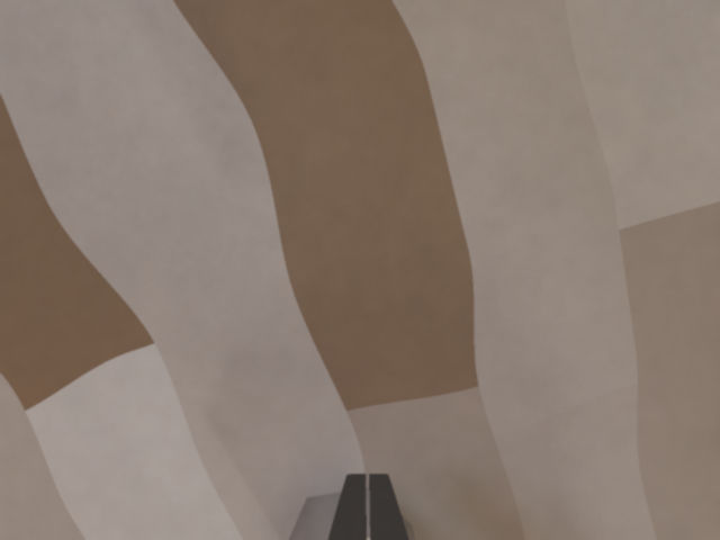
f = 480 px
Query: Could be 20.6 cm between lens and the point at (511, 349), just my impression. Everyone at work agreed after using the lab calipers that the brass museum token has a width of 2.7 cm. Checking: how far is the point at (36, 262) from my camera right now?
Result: about 13.1 cm
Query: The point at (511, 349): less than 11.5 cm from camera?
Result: no
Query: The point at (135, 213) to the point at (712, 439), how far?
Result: about 19.7 cm
